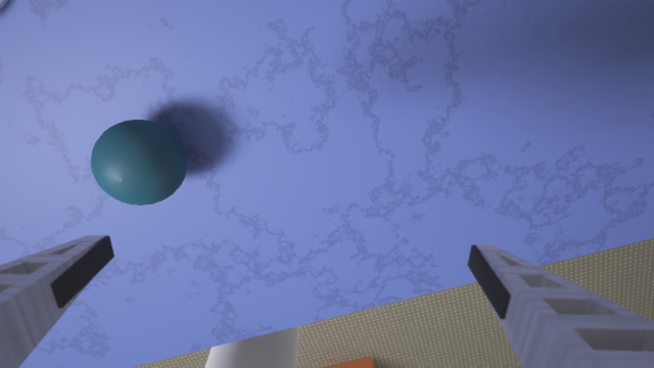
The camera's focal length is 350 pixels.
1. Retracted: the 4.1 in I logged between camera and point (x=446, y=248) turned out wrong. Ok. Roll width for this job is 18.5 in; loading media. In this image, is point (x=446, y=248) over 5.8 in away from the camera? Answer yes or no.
yes
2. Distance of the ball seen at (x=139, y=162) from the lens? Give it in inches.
about 6.2 in
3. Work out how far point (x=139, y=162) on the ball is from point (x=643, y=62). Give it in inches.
about 10.1 in
